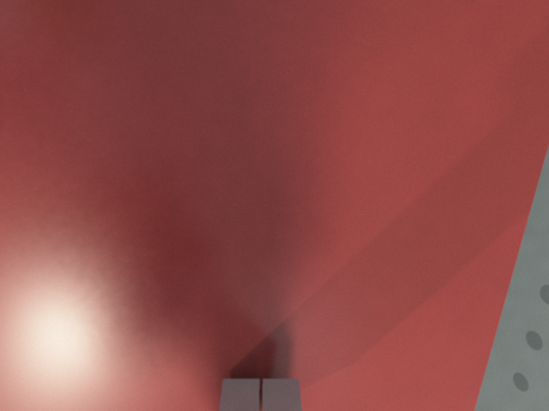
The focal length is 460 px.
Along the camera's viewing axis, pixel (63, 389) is 11 centimetres out.
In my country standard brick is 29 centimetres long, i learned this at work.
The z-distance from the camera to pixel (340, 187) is 12 centimetres.
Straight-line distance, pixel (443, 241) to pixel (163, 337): 8 centimetres.
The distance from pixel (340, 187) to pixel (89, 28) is 7 centimetres.
